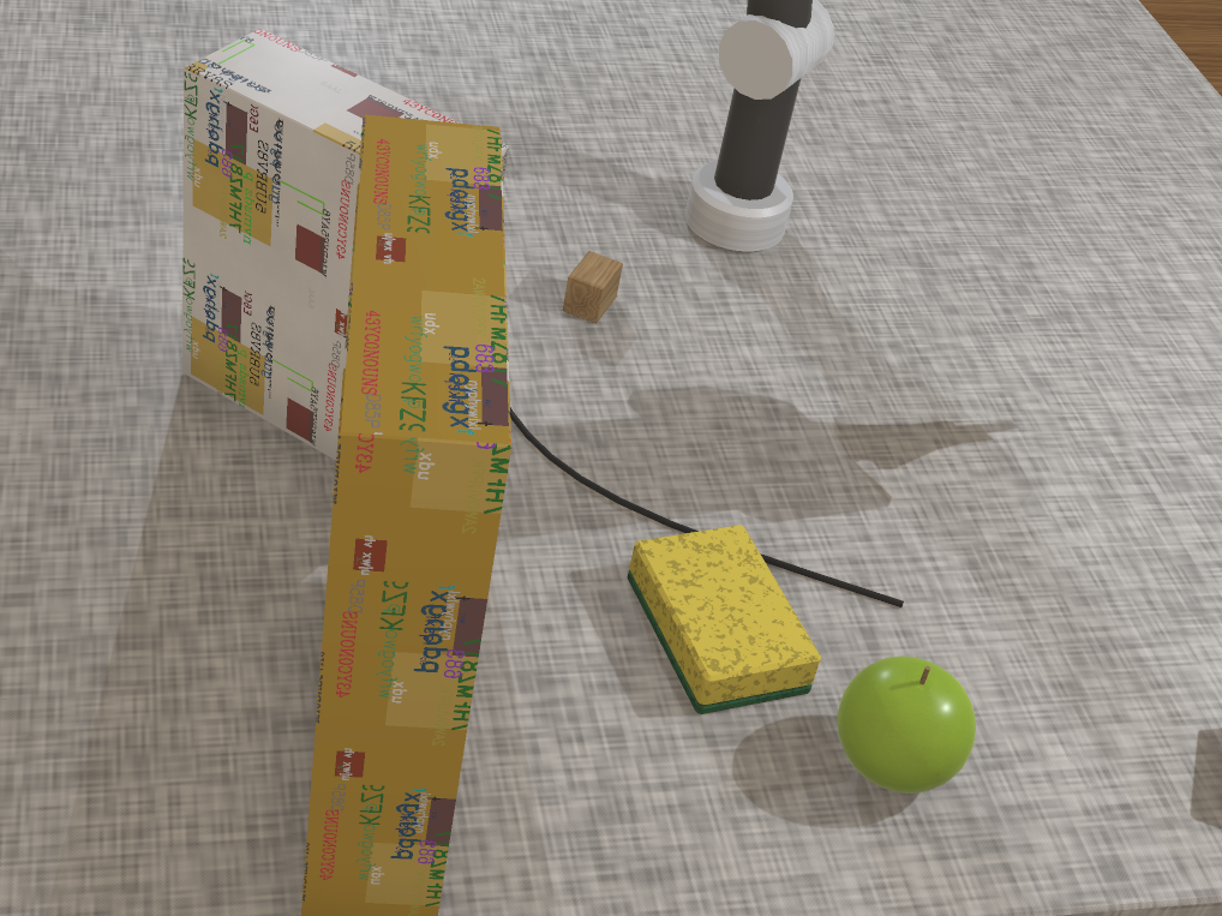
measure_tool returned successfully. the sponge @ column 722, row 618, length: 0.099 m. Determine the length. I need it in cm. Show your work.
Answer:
True size = 9.9 cm, as given
No estimate is needed, so the answer is 9.9 cm.
